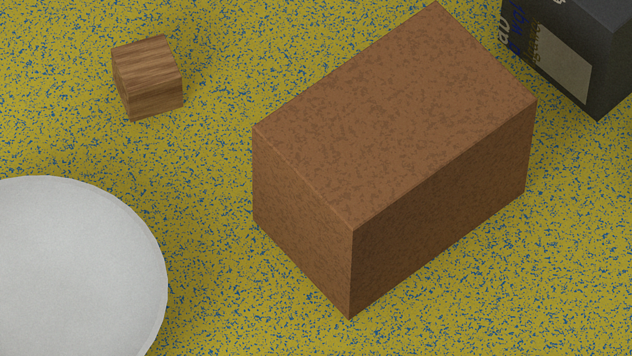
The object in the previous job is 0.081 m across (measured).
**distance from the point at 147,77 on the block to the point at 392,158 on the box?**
around 0.15 m

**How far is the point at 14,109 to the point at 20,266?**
around 0.09 m

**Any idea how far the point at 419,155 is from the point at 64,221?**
around 0.17 m

